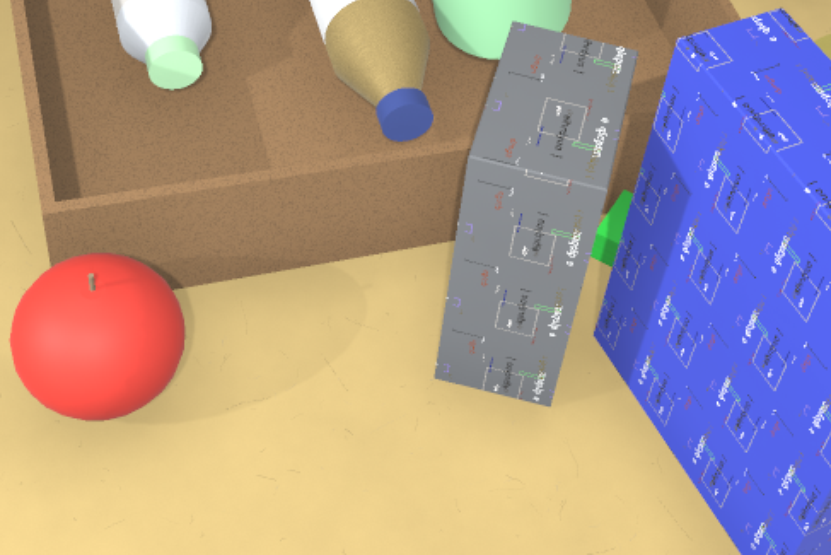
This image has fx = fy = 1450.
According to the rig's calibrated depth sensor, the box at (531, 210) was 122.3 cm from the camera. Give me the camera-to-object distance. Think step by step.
Depth = 122.3 cm (your figure)
So the depth is 122.3 cm.
